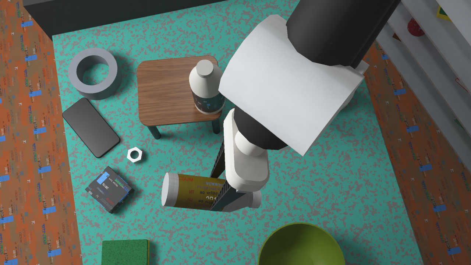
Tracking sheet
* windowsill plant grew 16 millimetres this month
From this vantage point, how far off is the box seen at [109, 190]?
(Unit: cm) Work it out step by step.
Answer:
Physical size ≈ 8.2 cm
Endpoints: (96, 177), (122, 202)
Apparent size = √((122 − 96)² + (202 − 177)²) = 36 px
Focal length ≈ 470 px
Depth = focal length × physical size ÷ apparent size = 470 × 8.2 ÷ 36 = 107.1 cm
